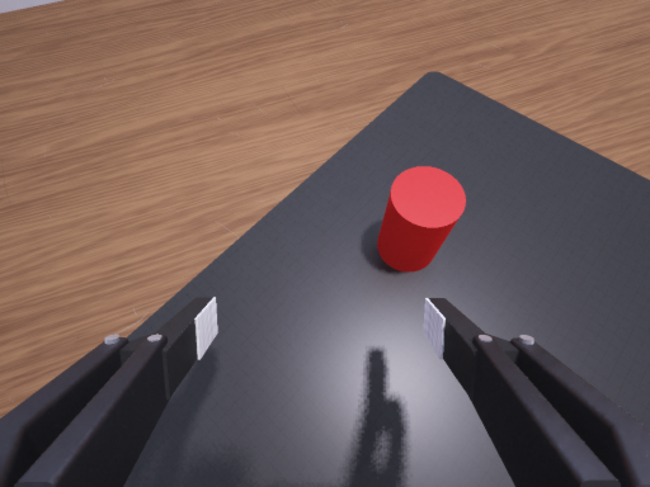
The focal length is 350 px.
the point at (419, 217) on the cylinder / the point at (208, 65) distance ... 34 centimetres.
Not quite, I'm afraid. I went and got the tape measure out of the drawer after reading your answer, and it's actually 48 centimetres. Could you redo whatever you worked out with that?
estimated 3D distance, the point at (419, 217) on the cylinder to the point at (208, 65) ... 48 centimetres.
